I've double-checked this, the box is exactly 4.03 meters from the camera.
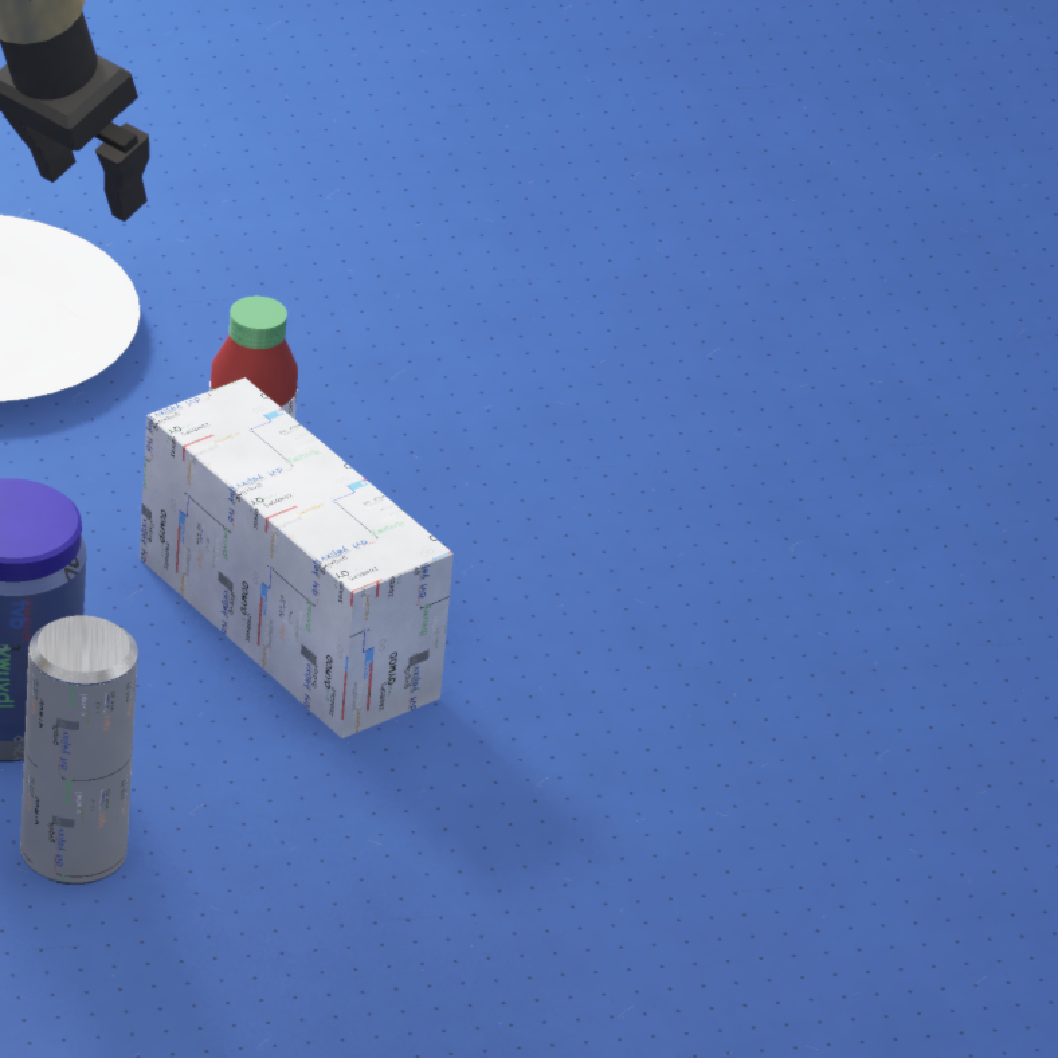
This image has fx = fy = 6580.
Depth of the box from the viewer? 4.03 meters
